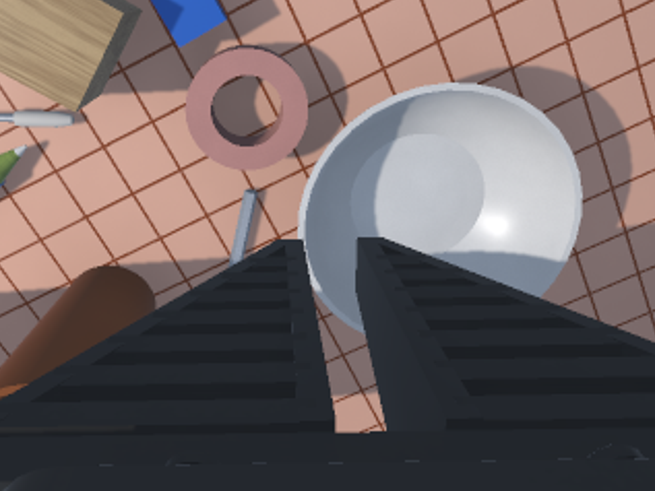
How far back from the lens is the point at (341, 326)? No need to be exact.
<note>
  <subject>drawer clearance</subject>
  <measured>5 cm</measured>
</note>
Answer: around 32 cm
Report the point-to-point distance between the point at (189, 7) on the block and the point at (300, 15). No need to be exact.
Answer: around 5 cm
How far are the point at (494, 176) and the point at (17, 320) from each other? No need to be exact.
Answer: around 26 cm
